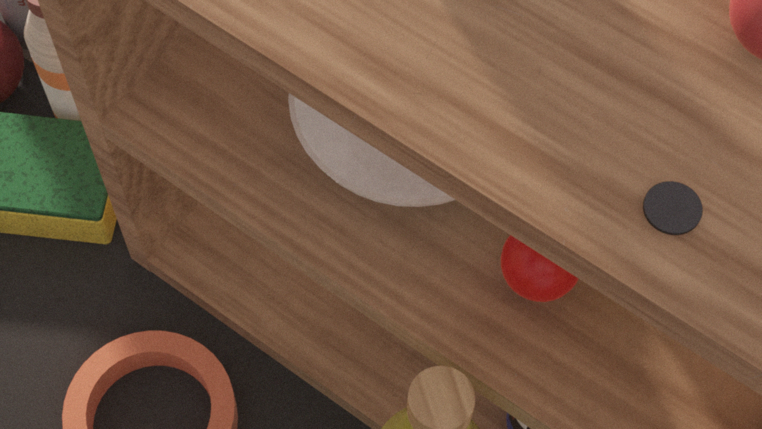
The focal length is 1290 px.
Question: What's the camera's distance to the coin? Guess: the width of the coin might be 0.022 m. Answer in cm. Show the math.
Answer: True span ≈ 2.1 cm
Edges: (646, 195), (699, 221)
Span in pixels = sqrt((699 - 646)^2 + (221 - 195)^2) = 59 px
Distance from the camera = focal length * true span / span in pixels = 1290 * 2.1 / 59 = 45.9 cm
